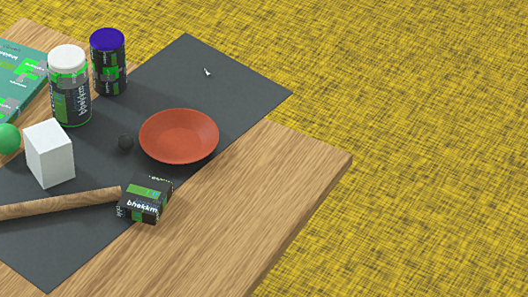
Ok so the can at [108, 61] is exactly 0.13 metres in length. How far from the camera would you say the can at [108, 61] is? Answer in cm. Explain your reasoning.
Real size = 13.0 cm (from the question)
Edge pixels: (106, 27), (110, 95)
Size in the image = √((110 - 106)² + (95 - 27)²) = 68 px
Focal length ≈ 1360 px
Depth = focal length · real size / size in the image = 1360 · 13.0 / 68 = 260.0 cm
